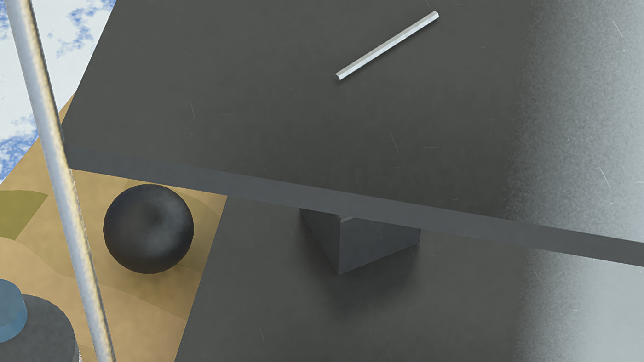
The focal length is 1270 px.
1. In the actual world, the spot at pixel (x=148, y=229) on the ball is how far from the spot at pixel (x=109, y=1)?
Roughly 133.5 cm.
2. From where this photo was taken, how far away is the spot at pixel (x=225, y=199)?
Roughly 84.7 cm.
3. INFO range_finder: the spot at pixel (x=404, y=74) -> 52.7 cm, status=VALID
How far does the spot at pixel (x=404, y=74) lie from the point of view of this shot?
52.7 cm.
